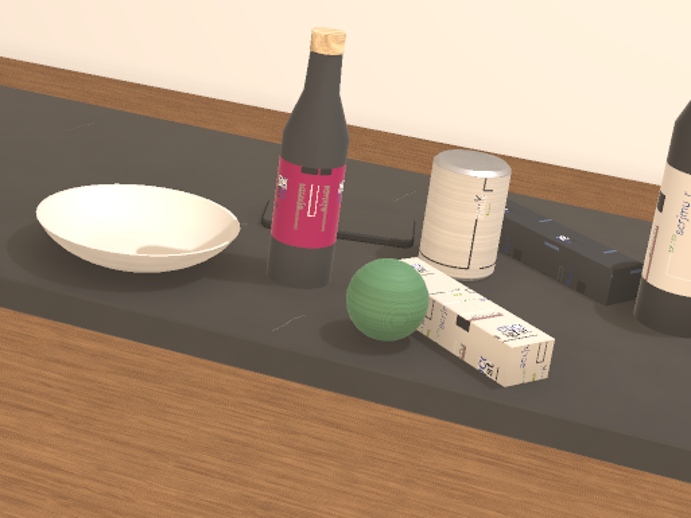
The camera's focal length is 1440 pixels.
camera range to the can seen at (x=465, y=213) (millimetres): 1345
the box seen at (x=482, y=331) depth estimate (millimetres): 1179
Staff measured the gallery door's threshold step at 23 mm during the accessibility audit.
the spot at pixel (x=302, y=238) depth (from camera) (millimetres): 1286
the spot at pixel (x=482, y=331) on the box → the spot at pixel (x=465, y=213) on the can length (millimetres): 195
